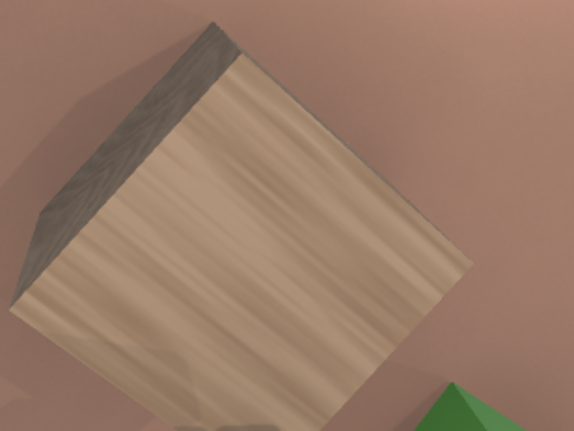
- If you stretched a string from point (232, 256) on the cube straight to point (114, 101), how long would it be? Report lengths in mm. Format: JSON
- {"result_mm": 47}
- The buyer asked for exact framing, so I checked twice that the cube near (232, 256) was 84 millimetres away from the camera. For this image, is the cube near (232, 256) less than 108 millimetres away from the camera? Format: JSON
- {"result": true}
